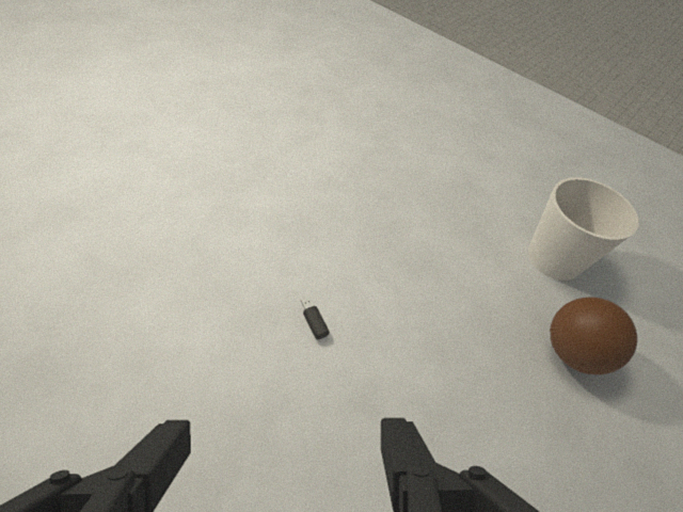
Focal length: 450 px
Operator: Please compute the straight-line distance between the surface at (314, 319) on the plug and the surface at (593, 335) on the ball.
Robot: 22.9 cm
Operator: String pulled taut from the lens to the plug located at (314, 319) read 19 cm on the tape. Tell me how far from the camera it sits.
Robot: 19 cm
